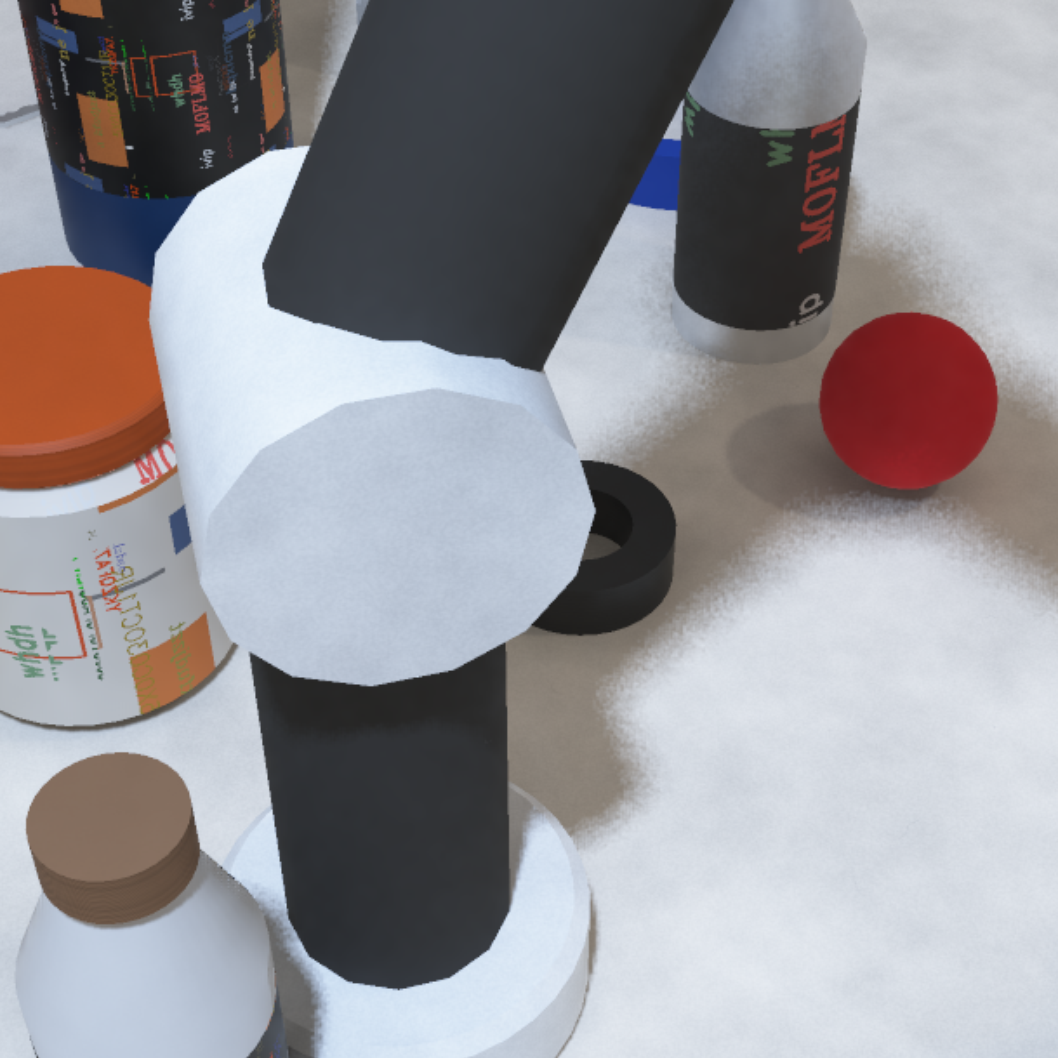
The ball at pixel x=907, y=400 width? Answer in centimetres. 5.4 cm
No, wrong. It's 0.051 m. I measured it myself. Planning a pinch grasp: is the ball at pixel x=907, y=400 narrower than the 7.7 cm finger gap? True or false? true
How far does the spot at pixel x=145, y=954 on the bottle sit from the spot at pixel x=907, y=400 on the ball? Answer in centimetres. 30.5 cm
